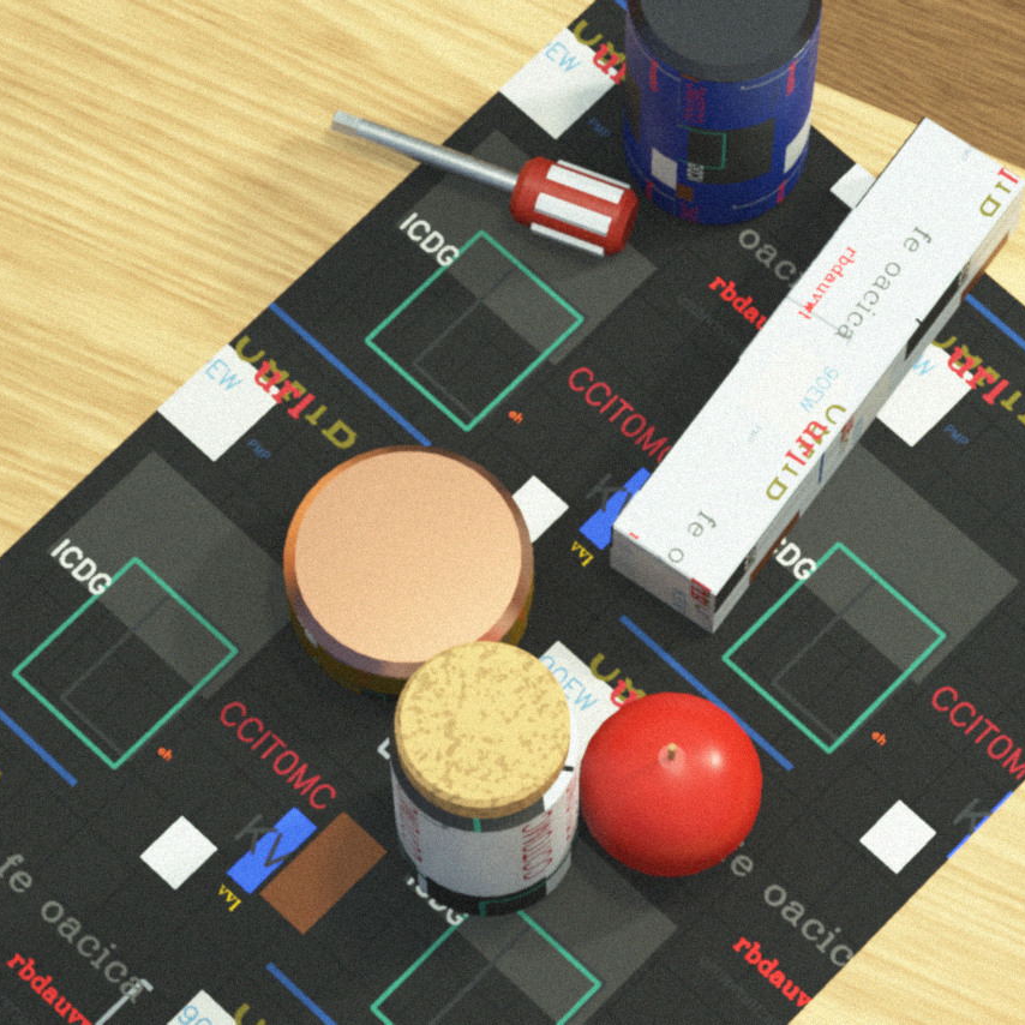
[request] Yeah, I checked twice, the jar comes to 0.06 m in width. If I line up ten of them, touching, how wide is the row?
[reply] 0.6 m
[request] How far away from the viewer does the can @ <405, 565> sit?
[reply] 1.74 m
